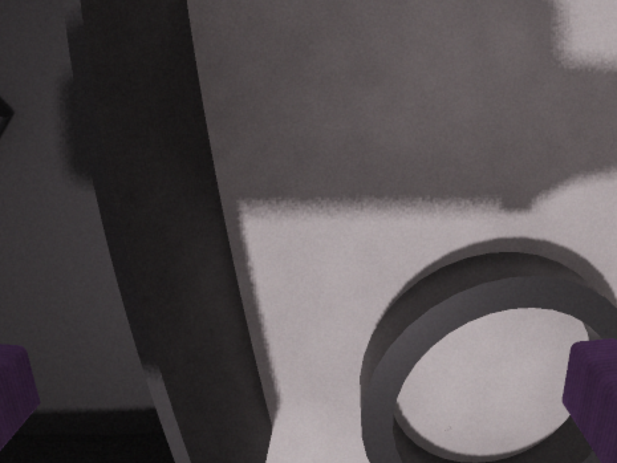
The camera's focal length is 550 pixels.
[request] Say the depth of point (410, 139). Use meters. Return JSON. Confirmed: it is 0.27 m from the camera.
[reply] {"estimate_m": 0.27}
